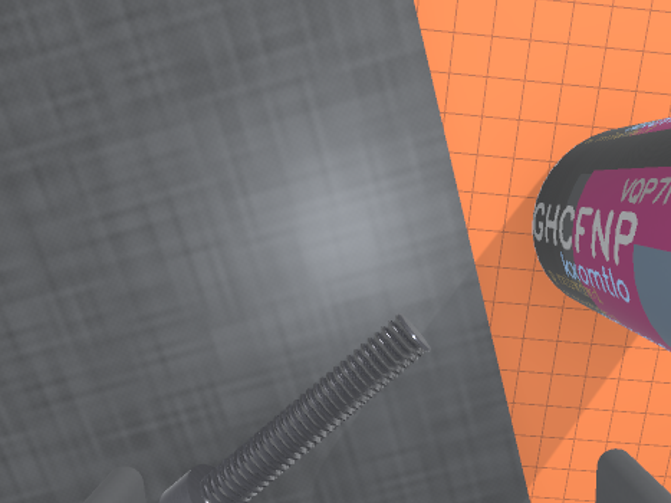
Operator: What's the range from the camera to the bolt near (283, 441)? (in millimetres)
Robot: approximately 195 mm
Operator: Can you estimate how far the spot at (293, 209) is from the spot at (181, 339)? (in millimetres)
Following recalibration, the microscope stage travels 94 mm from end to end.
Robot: approximately 73 mm
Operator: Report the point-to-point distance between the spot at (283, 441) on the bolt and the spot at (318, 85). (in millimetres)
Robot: approximately 139 mm
